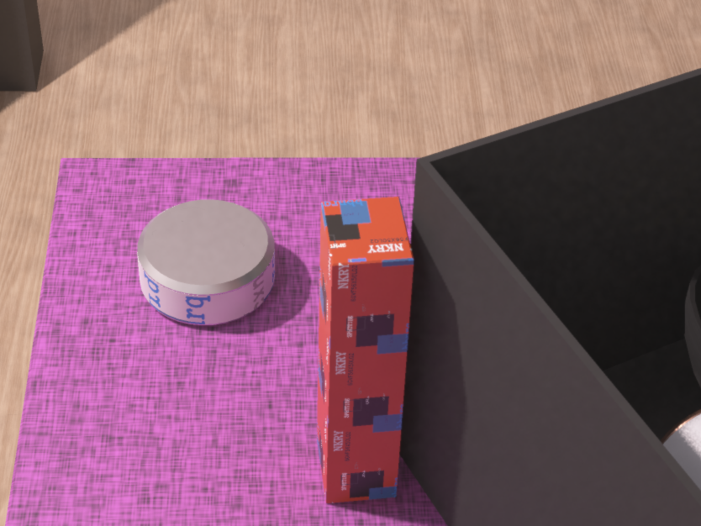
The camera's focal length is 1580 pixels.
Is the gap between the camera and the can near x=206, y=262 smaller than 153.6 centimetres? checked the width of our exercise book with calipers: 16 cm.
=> yes
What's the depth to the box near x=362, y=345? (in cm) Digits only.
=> 79.2
